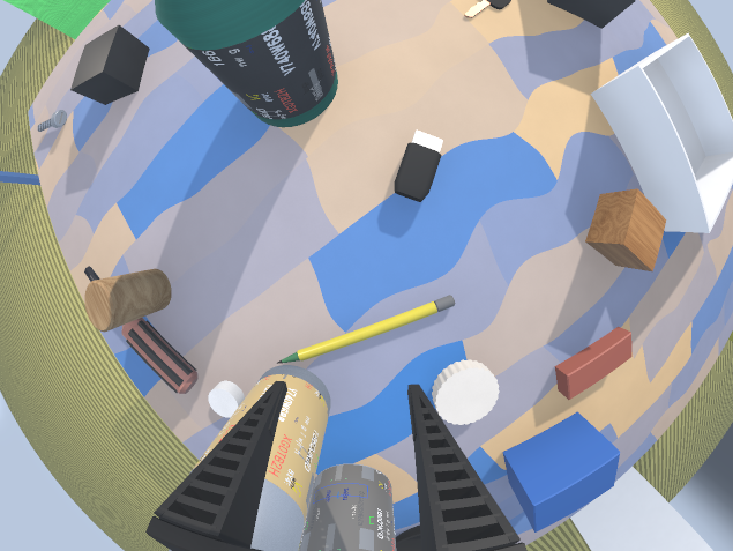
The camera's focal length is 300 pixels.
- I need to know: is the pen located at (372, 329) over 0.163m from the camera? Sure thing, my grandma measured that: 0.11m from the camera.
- No.
